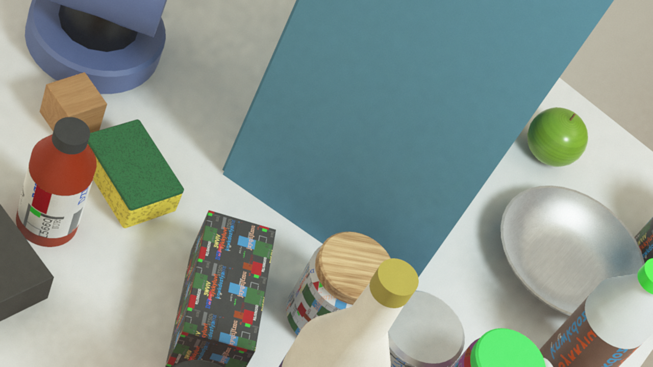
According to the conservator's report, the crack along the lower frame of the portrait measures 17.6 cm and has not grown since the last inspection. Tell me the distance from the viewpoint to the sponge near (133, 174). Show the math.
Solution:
Actual size ≈ 9.7 cm
Edges: (104, 129), (158, 216)
Size in the image = √((158 − 104)² + (216 − 129)²) = 102 px
Focal length ≈ 1290 px
Distance = focal length × actual size / size in the image = 1290 × 9.7 / 102 = 122.7 cm
